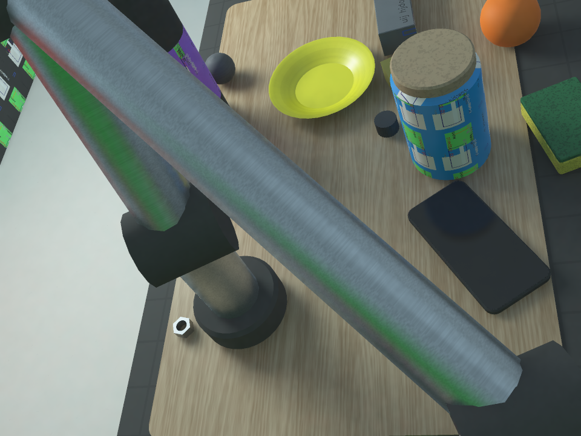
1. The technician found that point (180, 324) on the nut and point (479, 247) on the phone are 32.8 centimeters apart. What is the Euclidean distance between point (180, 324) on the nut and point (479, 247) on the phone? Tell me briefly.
It's 32.8 centimeters.
